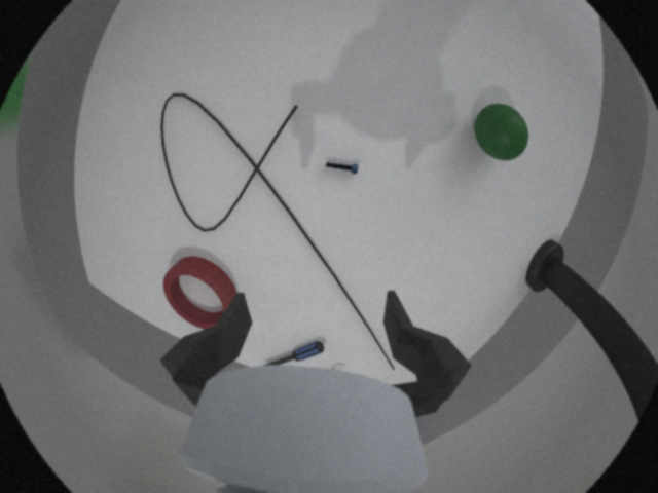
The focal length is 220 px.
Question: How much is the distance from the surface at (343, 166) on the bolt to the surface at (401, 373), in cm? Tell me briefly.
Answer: Straight line: 35.4 cm.

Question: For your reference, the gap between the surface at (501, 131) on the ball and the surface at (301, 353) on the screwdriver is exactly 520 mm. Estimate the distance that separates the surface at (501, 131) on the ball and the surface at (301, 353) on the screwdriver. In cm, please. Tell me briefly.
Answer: 52 cm

